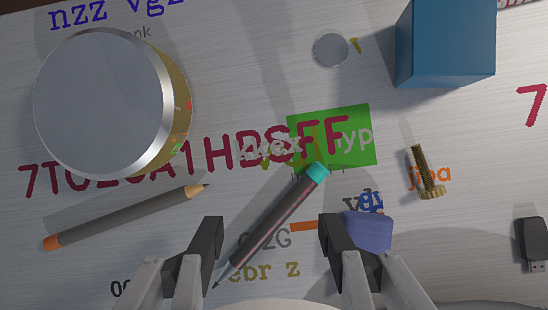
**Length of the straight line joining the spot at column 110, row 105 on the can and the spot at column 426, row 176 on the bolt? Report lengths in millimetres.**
~177 millimeters.

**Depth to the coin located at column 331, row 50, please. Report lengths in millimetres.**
~198 millimeters.

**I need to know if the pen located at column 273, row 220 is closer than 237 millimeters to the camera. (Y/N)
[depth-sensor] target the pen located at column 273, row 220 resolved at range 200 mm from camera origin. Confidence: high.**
Y.

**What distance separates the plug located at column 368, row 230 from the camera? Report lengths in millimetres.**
~186 millimeters.

